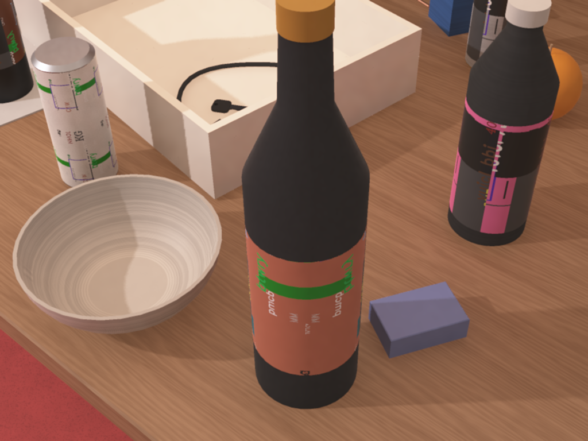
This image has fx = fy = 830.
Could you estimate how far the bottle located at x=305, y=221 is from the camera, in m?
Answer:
0.469 metres
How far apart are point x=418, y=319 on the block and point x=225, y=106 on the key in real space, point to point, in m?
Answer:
0.338 metres
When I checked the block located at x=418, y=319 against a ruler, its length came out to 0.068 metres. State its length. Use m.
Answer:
0.068 metres
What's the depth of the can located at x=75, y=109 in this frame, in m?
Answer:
0.707 metres
